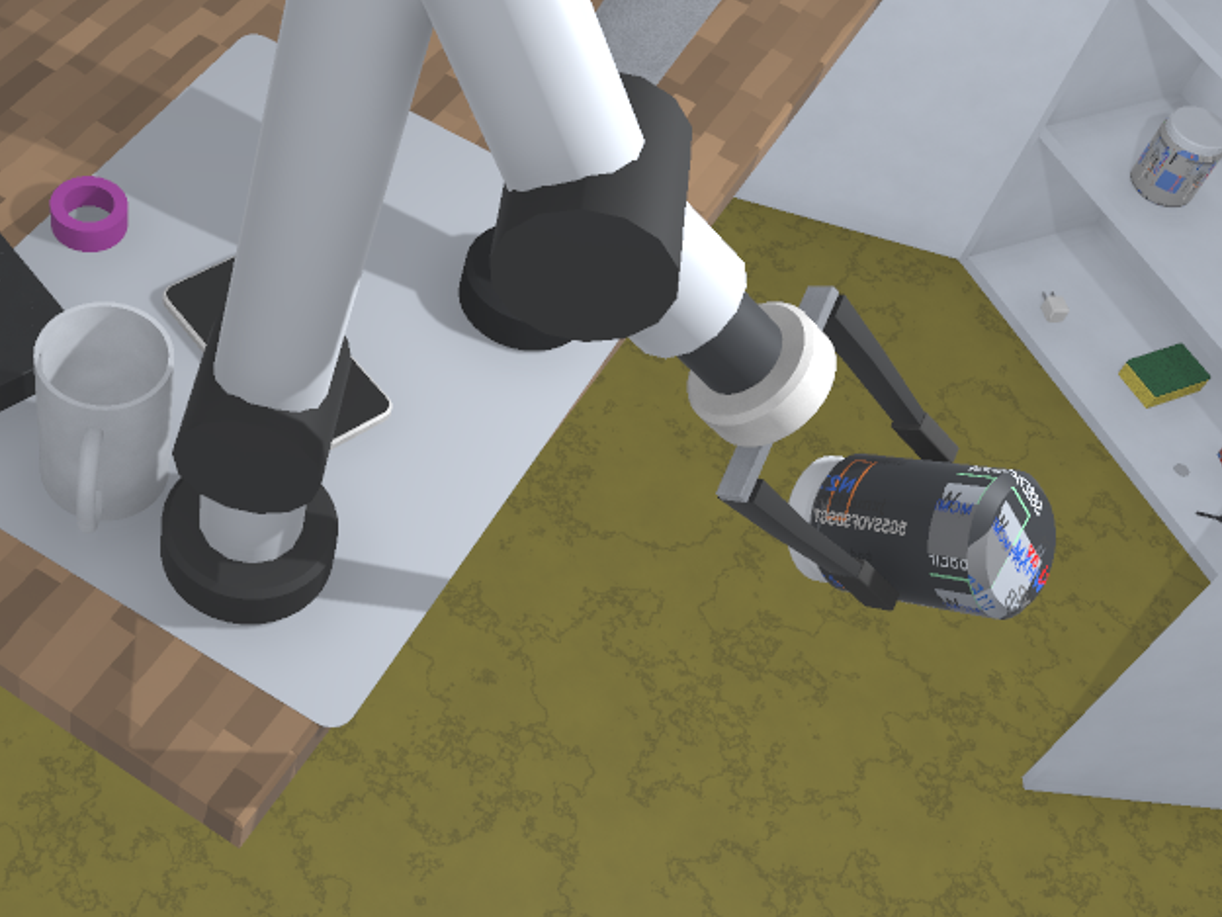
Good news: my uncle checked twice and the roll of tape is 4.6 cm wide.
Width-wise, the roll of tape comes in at 4.6 cm.
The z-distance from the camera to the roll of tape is 107.3 cm.
